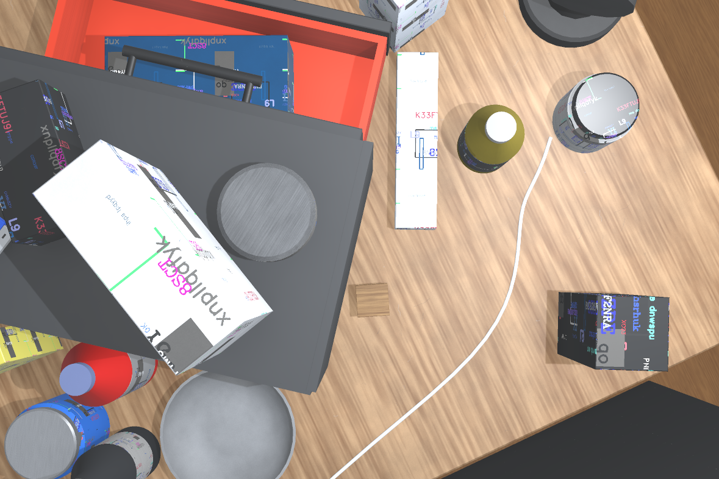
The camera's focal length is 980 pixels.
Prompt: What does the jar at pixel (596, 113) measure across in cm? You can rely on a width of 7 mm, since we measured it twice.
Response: It looks closer to 7 centimetres, so I'd double-check that 7 mm.

